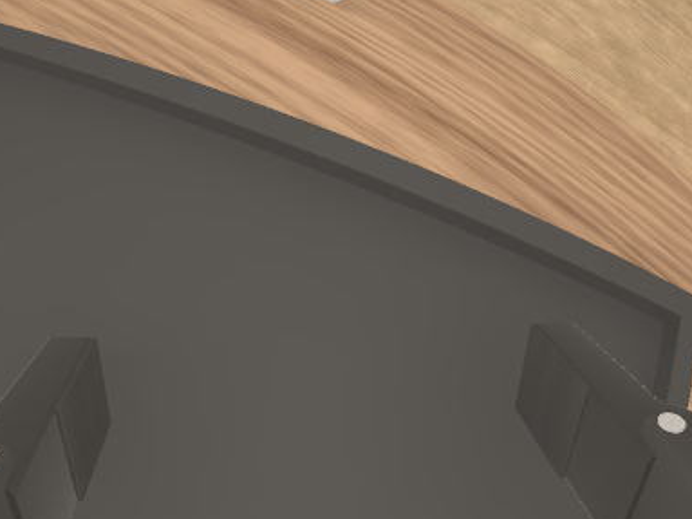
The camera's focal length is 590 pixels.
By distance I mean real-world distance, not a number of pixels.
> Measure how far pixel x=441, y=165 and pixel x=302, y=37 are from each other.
2.1 inches
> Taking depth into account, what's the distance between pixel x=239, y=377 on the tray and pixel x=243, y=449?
0.6 inches
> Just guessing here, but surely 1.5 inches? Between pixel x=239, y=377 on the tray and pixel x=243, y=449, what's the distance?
0.6 inches
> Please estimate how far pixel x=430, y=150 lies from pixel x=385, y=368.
2.3 inches
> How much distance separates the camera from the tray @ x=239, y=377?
4.8 inches
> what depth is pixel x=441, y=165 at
5.9 inches
